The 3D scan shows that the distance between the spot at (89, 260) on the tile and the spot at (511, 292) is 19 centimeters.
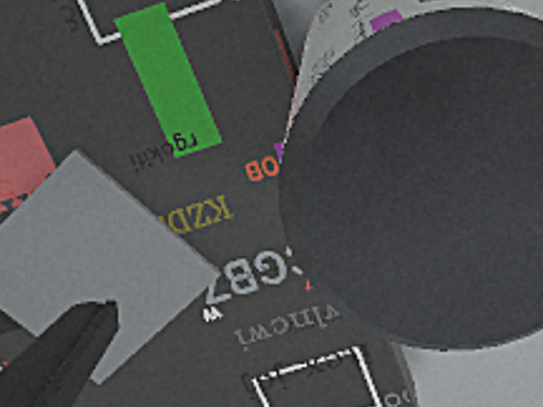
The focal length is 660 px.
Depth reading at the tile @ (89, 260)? It's 28.7 centimeters away.
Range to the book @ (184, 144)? Depth: 26.5 centimeters.
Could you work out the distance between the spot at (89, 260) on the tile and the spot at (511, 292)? 19 centimeters
